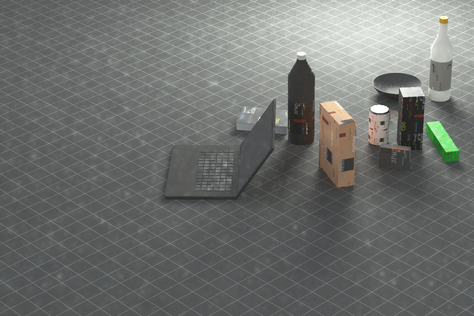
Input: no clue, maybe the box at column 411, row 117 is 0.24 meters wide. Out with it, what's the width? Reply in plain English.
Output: It measures about 0.08 meters.
